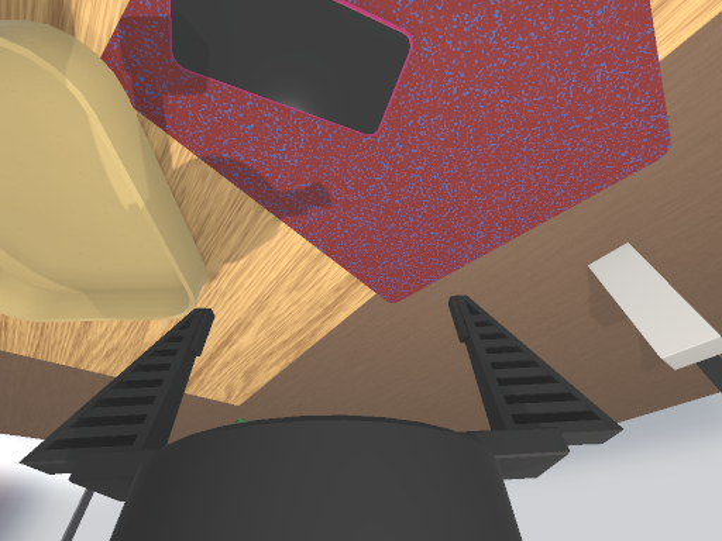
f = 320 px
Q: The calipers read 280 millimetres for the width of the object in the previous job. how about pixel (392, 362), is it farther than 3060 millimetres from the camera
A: No.
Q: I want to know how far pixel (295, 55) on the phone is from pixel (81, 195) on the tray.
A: Around 220 millimetres, point to point.
